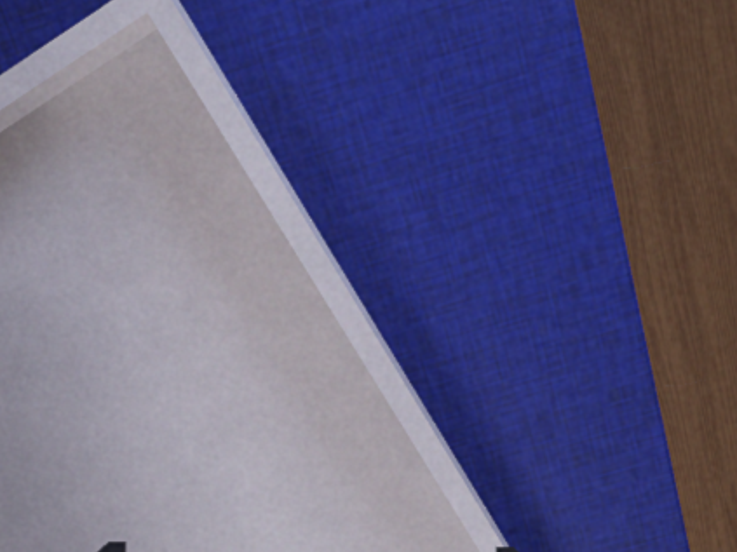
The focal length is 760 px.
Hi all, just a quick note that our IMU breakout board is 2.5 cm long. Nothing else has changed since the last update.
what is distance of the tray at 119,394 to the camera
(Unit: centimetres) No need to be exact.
26
